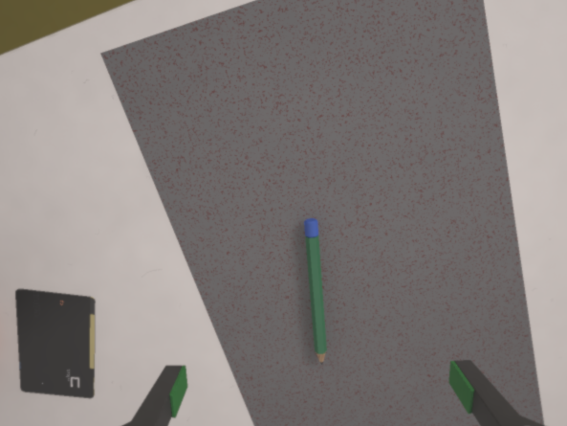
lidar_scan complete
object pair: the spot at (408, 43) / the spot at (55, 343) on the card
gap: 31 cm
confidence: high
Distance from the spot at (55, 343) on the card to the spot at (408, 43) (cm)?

31 cm

